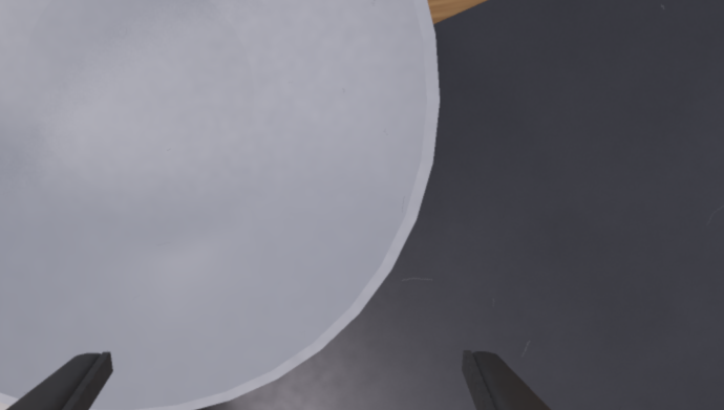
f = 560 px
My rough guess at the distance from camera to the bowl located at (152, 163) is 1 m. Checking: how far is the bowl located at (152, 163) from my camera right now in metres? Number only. 0.184
